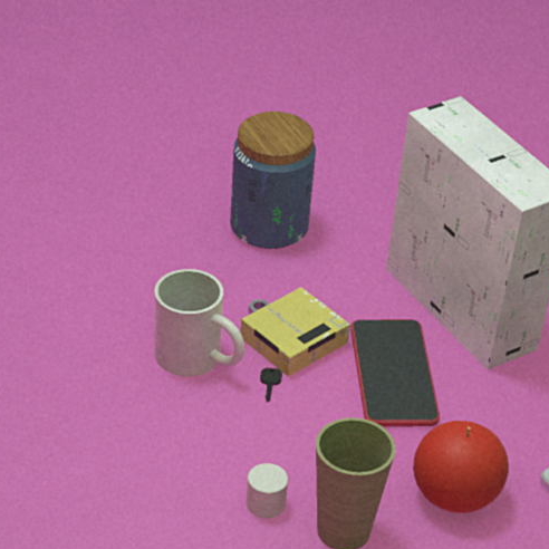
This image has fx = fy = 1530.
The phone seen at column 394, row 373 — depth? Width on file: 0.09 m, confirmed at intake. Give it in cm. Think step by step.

Physical size ≈ 9.0 cm (from the question)
Edge pixels: (359, 378), (429, 367)
Size in the image = √((429 − 359)² + (378 − 367)²) = 71 px
Distance from the camera = focal length × physical size ÷ size in the image = 1530 × 9.0 ÷ 71 = 193.9 cm
